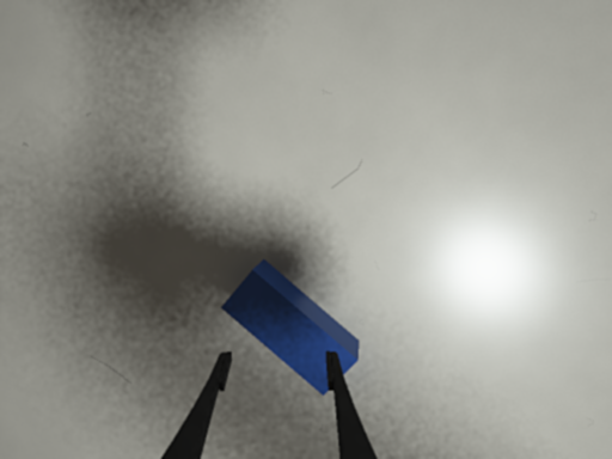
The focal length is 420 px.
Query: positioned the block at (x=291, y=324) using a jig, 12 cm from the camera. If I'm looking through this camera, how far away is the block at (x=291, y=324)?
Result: 12 cm
